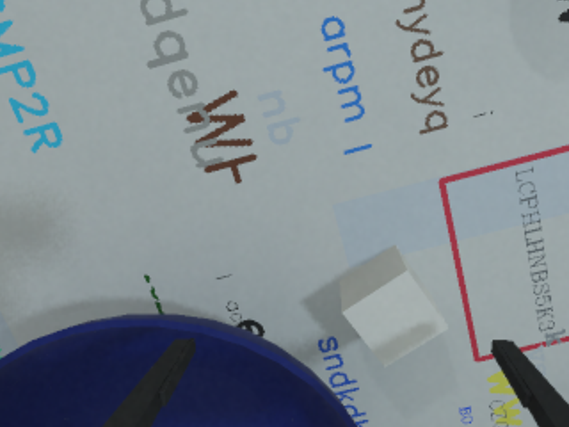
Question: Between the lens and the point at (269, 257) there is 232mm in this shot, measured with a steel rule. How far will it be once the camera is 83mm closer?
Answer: 149mm.

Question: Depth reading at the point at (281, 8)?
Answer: 200mm.

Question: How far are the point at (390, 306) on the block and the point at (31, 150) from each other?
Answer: 190mm.

